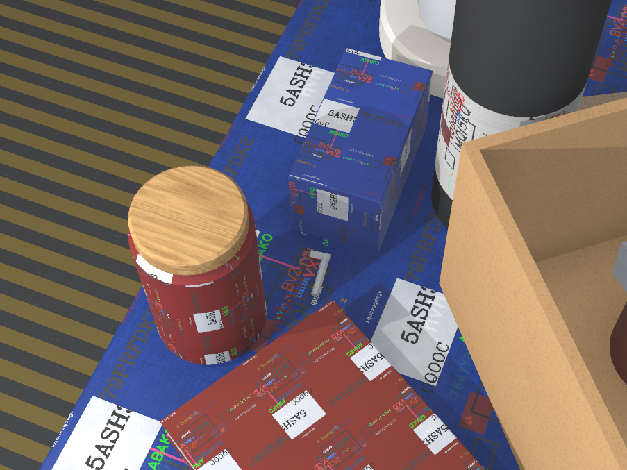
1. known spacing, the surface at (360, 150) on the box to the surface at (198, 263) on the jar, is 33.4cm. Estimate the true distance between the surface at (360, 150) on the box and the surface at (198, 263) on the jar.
It's 33.4cm, as stated.
